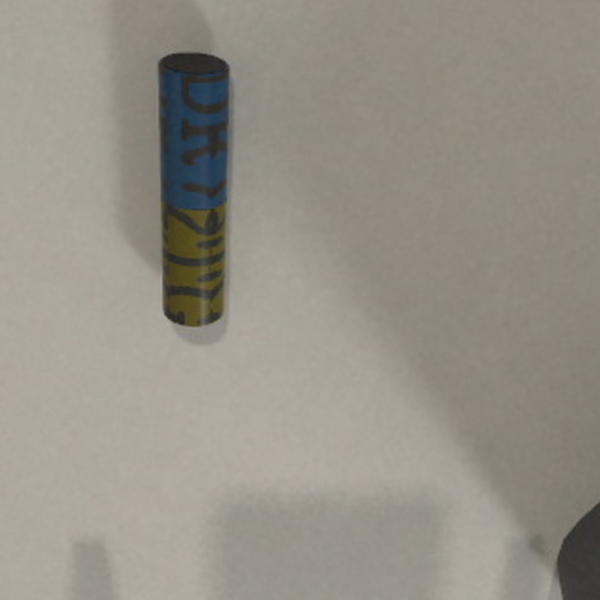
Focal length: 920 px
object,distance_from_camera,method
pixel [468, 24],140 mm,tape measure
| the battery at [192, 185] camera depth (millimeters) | 147 |
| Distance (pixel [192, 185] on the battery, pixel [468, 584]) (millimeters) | 114 |
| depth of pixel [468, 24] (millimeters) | 140 |
